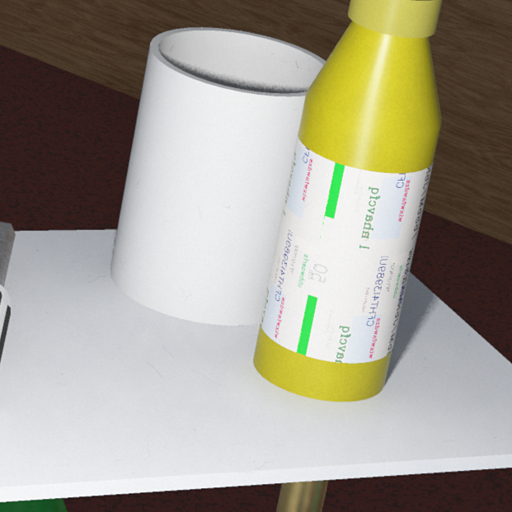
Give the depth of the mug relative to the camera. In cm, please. 97.2 cm, roughly.
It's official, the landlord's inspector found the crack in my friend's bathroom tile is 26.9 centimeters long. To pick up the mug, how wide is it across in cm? Probably around 5.9 cm.
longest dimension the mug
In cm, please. Around 11 cm long.
